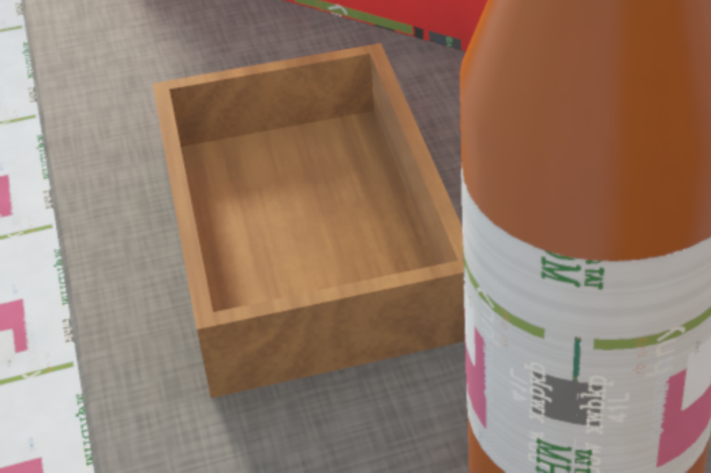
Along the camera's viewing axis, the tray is 0.435m out.
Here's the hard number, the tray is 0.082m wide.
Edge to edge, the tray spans 0.082m.
